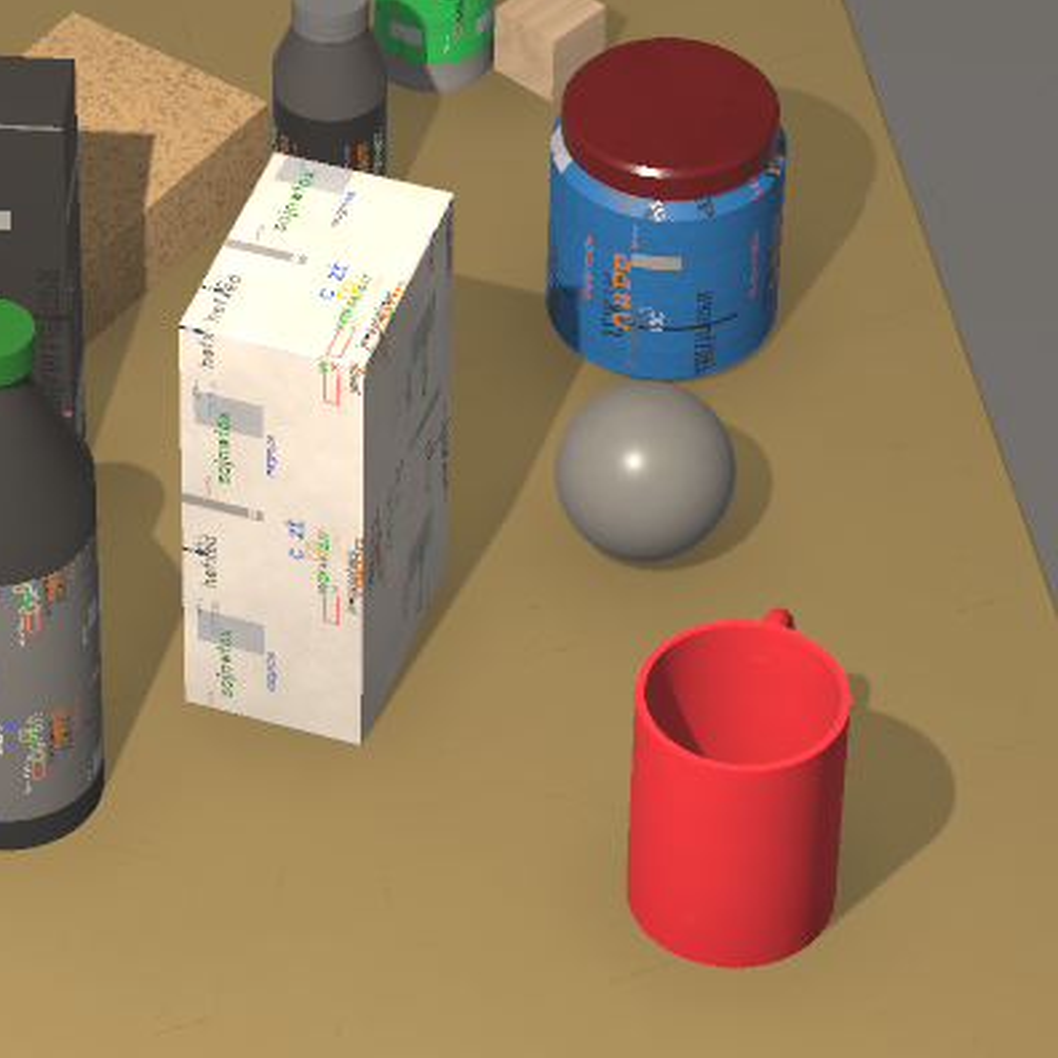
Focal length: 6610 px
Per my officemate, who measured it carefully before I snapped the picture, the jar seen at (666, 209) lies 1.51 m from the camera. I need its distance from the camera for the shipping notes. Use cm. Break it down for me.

Depth = 151.0 cm (from the question)
Answer: 151.0 cm
